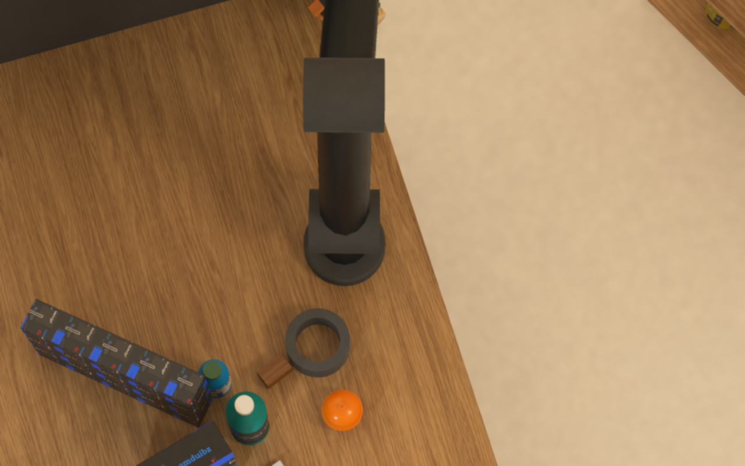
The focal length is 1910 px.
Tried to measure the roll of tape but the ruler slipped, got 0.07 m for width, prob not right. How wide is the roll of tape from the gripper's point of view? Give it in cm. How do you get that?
Distance ~ 320.2 cm
Opposite edges: (285, 342), (349, 342)
Apparent size = 349 - 285 = 64 px
Real size = distance * apparent size / focal length = 320.2 * 64 / 1910 = 10.7 cm
